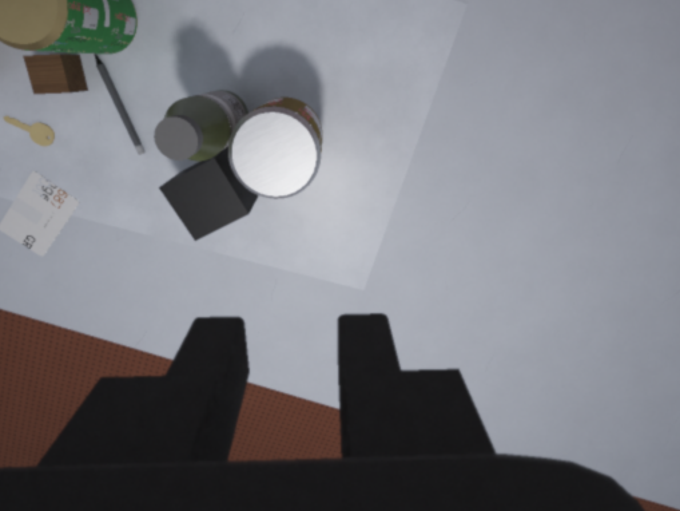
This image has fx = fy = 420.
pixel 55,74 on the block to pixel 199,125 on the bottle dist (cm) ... 18.2
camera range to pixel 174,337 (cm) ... 53.2
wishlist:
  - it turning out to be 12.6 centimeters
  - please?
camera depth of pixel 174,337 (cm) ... 53.2
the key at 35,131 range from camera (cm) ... 42
